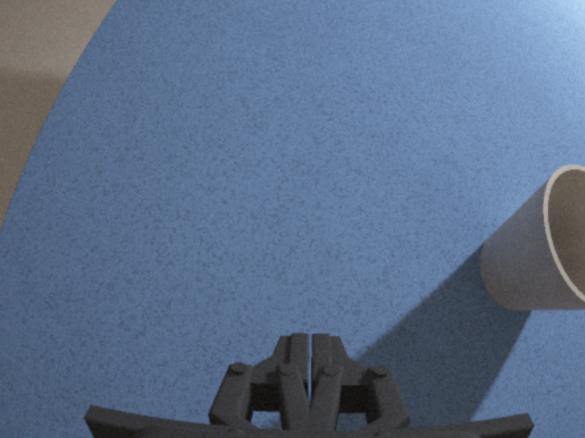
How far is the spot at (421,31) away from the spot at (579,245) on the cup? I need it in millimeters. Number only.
221

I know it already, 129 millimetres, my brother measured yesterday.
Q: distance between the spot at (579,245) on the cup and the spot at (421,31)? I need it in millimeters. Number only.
129

